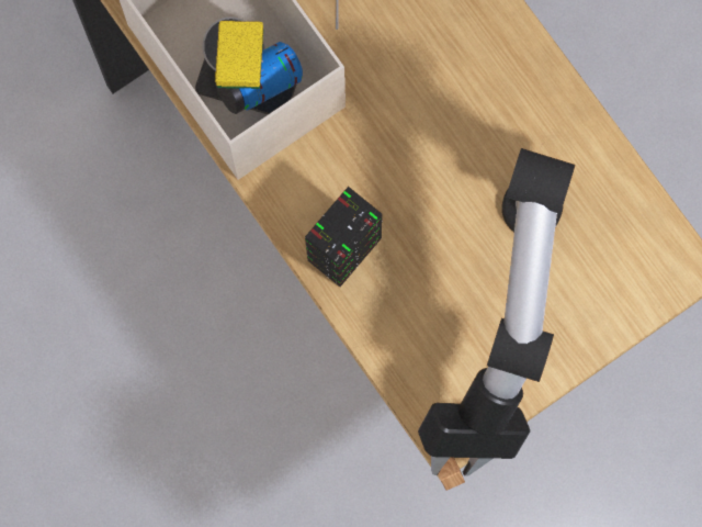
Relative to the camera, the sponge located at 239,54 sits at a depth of 3.45 meters.
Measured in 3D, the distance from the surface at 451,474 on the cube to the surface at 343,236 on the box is 0.37 meters.
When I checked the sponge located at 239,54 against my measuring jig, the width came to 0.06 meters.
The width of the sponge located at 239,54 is 0.06 meters.
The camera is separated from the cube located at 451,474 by 3.14 meters.
